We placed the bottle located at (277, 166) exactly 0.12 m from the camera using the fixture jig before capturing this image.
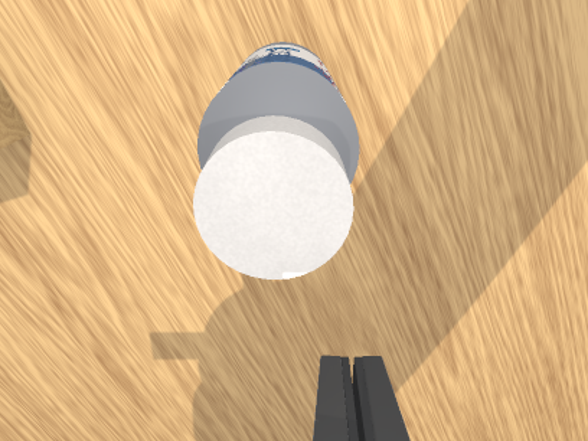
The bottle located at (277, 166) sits 0.12 m from the camera.
